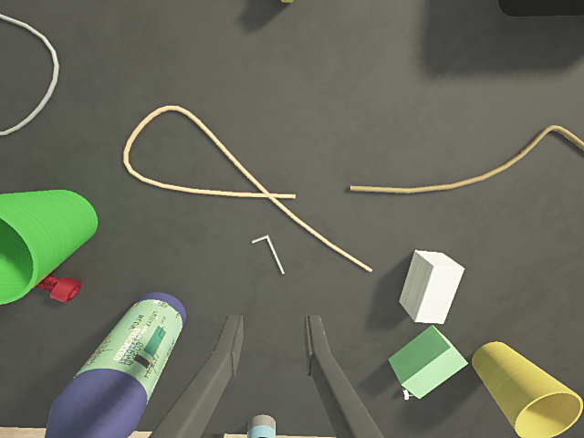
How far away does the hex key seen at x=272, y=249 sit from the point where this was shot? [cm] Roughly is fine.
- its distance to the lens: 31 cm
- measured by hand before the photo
31 cm.
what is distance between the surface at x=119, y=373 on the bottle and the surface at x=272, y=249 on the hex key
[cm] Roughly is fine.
18 cm.
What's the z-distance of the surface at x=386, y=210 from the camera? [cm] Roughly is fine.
31 cm.
